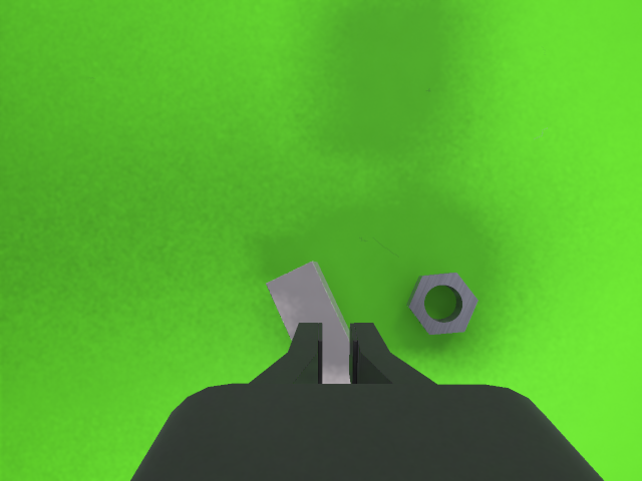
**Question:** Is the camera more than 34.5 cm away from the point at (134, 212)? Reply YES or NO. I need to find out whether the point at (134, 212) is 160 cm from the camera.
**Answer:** NO

